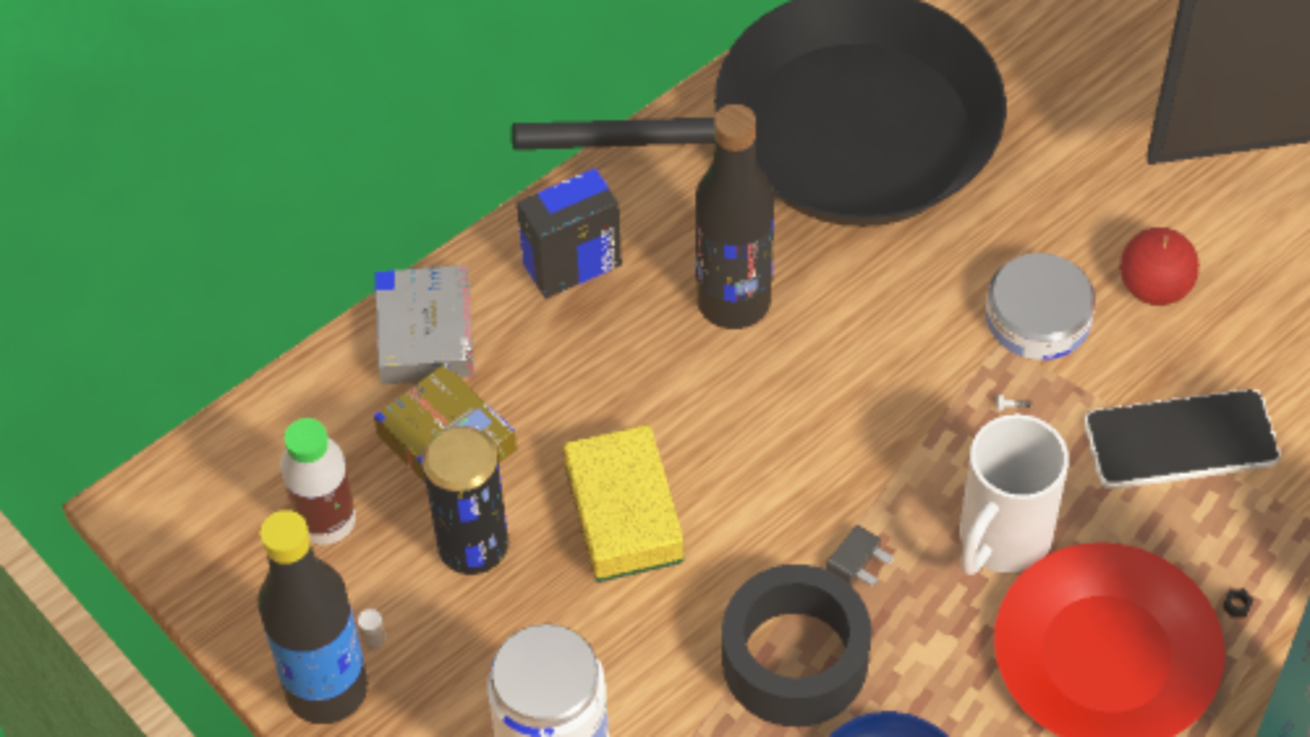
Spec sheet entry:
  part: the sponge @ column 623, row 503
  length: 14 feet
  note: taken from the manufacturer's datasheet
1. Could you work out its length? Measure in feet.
Roughly 0.4 feet. The 14 feet figure must have the wrong number or unit.
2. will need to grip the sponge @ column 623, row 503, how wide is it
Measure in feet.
About 0.2 feet.
